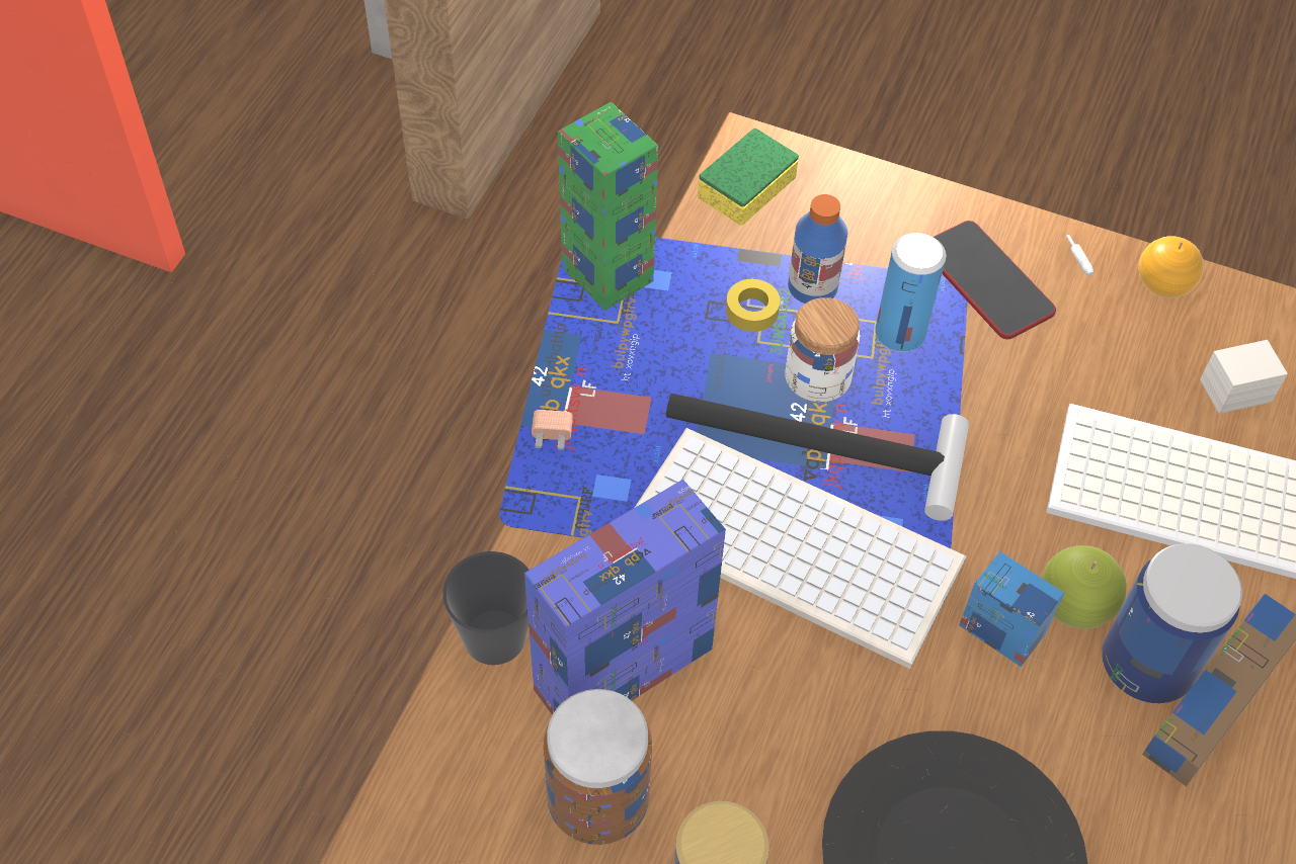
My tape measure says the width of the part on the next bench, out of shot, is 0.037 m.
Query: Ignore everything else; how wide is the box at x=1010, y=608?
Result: 0.07 m
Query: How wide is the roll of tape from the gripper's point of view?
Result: 0.05 m
